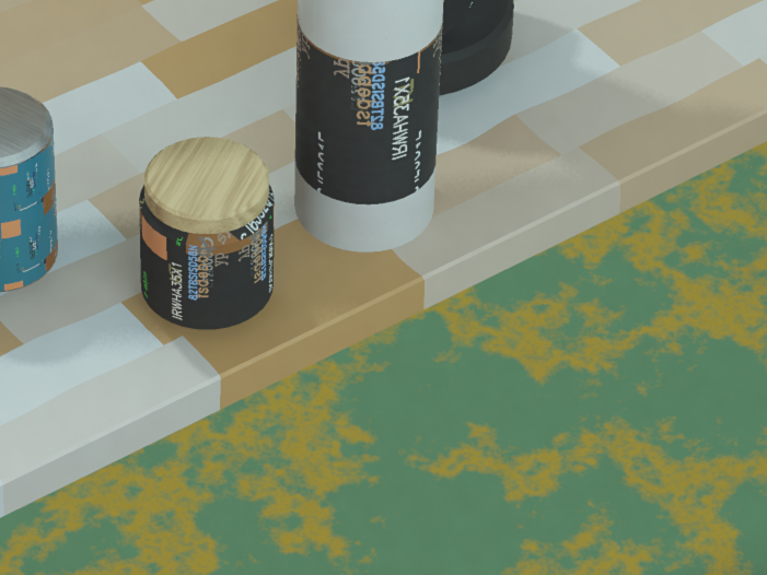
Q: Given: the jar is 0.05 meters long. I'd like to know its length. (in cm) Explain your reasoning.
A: Actual size = 5.0 cm (as stated)
So the length is 5.0 cm.
